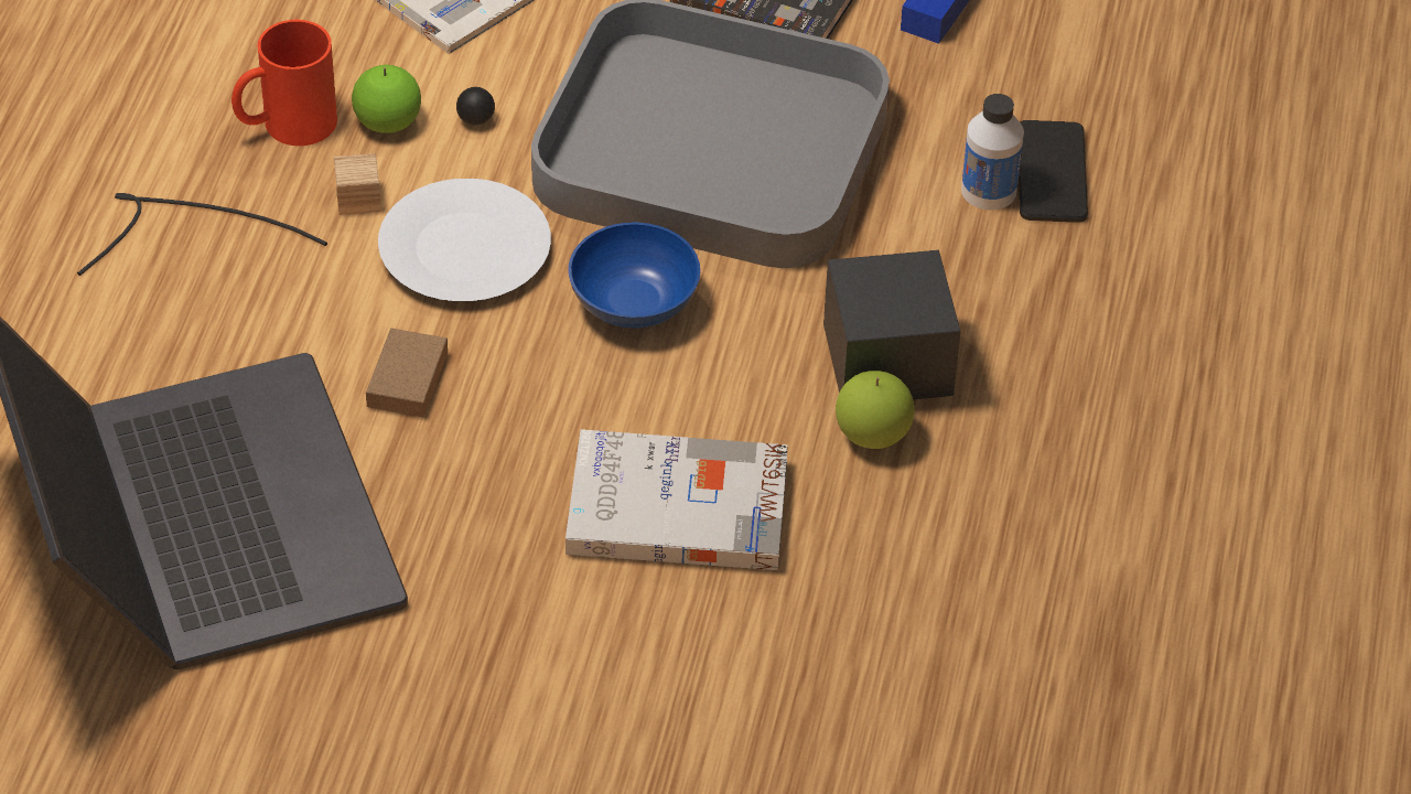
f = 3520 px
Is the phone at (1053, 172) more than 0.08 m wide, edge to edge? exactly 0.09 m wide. yes
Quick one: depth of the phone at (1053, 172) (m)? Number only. 4.86
